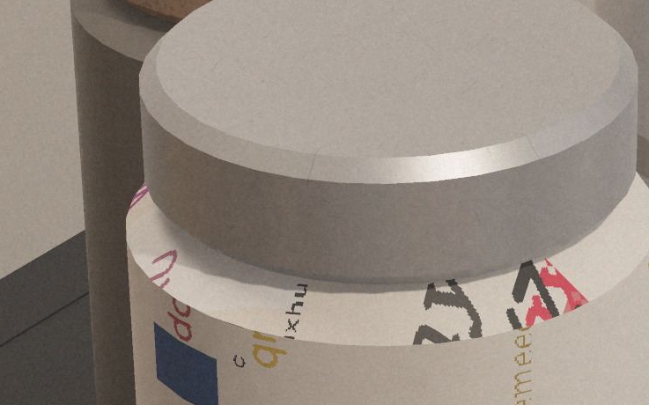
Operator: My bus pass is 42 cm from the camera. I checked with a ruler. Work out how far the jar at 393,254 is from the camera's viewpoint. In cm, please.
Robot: Roughly 35.9 cm from the viewpoint.
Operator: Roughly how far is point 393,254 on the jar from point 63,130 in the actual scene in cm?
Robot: 254.6 cm
